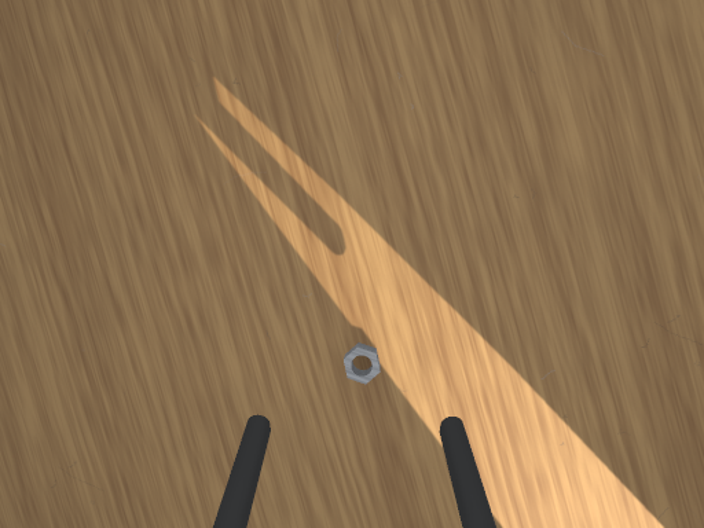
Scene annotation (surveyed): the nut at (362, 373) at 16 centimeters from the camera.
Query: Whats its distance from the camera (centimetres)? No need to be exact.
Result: 16 centimeters
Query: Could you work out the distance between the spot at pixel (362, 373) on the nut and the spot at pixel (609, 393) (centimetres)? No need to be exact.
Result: about 11 centimeters
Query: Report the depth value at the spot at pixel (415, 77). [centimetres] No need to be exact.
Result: about 16 centimeters
